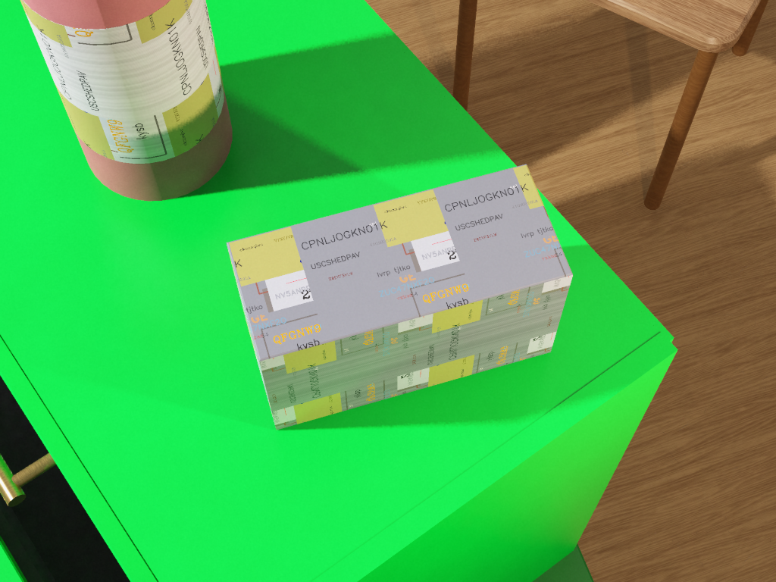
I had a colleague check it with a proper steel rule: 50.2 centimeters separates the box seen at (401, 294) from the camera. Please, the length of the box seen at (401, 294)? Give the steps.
Depth: about 50.2 cm (as stated)
Endpoints: (251, 336), (562, 250)
Size in pixels = sqrt((562 - 251)^2 + (336 - 250)^2) = 323 px
Focal length: about 1210 px
Actual size = depth * size in pixels / focal length = 50.2 * 323 / 1210 = 13.4 cm
